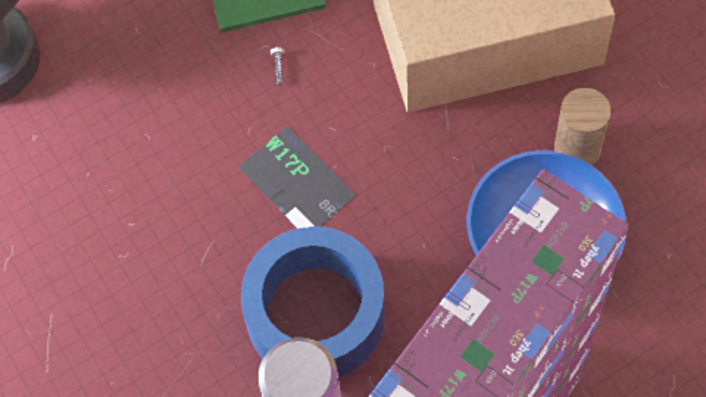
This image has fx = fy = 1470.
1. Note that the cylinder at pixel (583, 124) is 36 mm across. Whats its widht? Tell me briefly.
36 mm wide.
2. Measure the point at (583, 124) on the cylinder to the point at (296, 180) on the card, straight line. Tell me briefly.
237 mm
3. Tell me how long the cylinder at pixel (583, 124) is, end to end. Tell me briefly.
It's 58 mm long.
